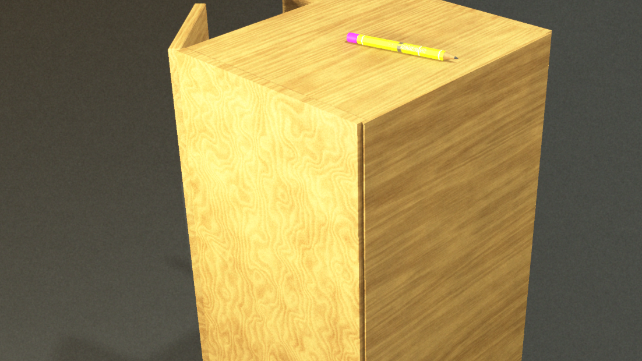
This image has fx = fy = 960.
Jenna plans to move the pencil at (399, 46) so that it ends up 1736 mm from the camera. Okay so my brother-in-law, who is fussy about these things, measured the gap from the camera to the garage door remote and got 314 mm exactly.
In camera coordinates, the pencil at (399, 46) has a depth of 1029 mm.
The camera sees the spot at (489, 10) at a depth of 3028 mm.
